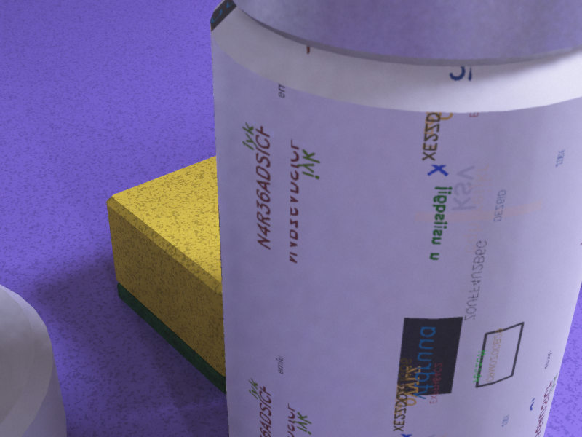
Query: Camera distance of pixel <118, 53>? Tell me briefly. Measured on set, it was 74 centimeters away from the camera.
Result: From what you told me, 74 centimeters.
